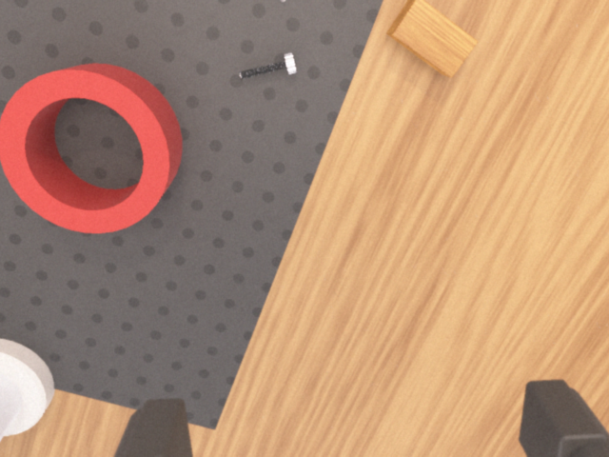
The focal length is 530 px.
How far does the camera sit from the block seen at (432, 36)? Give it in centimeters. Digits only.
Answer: 35.6
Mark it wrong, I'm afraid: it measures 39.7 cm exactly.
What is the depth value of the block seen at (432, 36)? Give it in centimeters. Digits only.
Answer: 39.7
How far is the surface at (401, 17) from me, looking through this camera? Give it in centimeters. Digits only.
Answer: 40.1
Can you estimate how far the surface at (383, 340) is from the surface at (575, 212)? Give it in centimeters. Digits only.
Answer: 21.6
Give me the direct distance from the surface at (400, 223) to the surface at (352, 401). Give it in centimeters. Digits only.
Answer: 20.2
